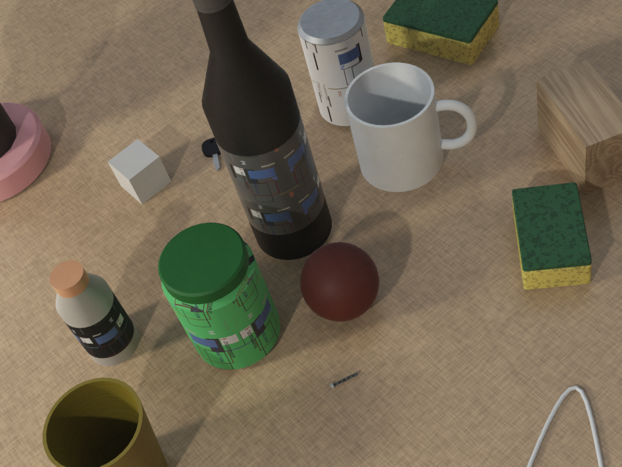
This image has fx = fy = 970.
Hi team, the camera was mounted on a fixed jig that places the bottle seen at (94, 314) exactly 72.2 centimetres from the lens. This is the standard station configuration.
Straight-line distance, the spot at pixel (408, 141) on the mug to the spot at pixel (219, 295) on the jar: 21 centimetres.
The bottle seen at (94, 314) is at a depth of 72.2 centimetres.
